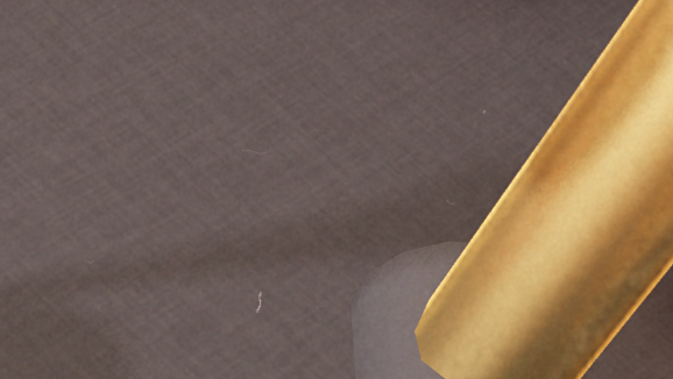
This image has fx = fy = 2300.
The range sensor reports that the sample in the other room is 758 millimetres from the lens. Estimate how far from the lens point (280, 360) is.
approx. 882 millimetres
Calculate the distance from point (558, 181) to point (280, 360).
approx. 280 millimetres
